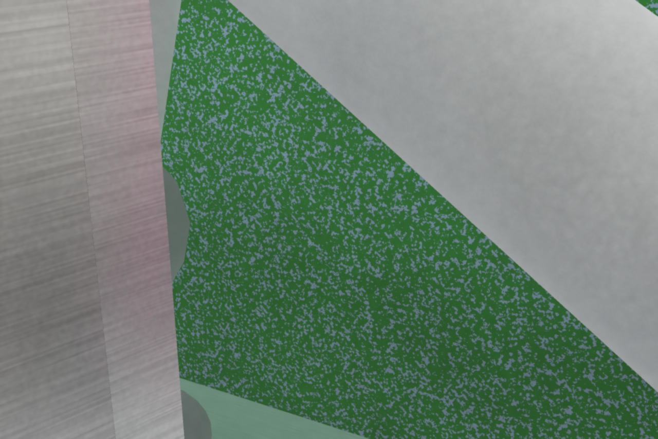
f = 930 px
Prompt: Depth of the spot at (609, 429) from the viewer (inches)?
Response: 21.6 inches.

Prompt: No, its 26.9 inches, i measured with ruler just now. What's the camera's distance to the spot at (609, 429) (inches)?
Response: 26.9 inches.

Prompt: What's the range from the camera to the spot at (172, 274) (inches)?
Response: 18.7 inches.

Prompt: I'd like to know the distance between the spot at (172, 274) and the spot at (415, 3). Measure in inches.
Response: 10 inches.

